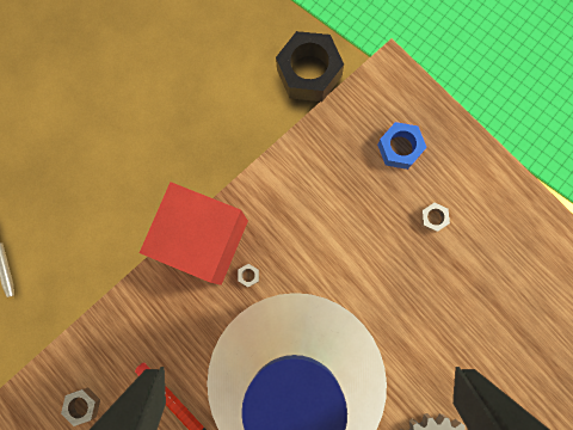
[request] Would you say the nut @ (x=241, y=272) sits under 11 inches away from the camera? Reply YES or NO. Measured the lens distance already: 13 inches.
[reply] NO.
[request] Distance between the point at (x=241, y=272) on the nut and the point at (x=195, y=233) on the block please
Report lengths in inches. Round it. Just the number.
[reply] 2
